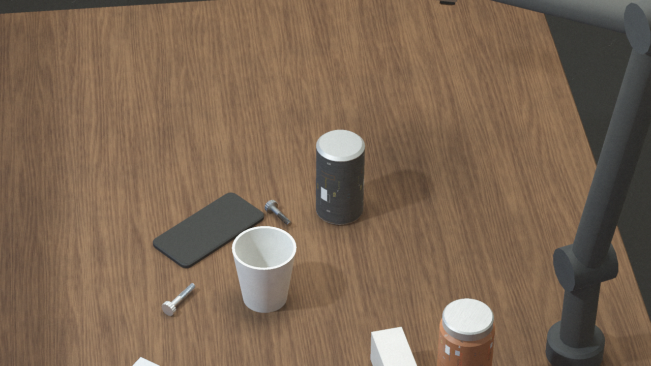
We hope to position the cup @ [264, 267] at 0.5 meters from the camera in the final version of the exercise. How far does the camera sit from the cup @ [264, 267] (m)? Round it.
2.6
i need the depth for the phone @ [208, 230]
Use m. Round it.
2.7
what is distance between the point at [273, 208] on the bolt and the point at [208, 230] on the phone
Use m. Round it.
0.1
